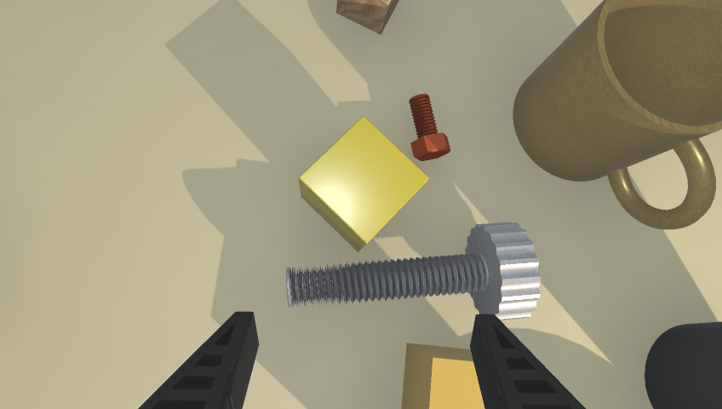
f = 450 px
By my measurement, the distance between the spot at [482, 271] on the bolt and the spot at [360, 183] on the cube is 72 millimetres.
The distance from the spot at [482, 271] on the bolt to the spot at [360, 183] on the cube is 72 millimetres.
